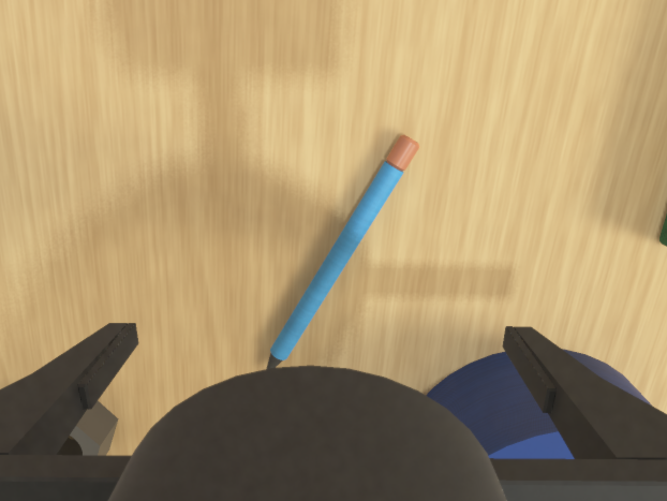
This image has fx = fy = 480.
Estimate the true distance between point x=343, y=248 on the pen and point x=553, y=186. 8 cm
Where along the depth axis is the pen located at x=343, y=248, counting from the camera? 17.4 cm
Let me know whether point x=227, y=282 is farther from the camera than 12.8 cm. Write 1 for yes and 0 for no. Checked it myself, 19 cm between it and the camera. 1
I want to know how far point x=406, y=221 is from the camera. 18 cm
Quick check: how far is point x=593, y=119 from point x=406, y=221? 7.3 cm
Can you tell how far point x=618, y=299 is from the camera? 18.8 cm
